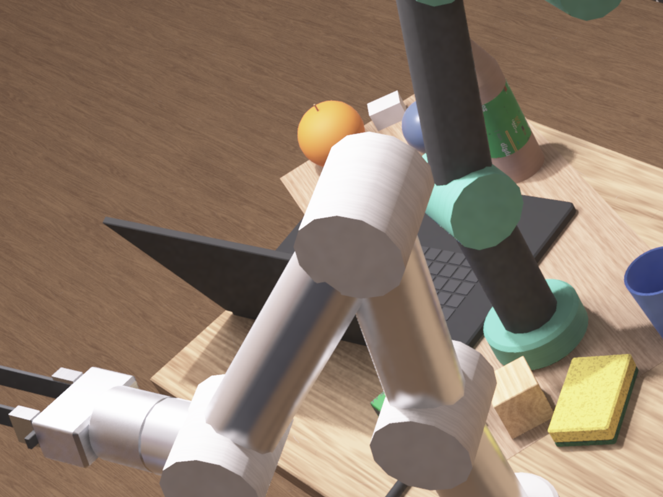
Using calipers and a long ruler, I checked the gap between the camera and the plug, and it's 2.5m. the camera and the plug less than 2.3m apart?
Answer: no
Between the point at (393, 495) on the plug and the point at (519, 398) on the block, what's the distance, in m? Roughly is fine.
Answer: 0.2m
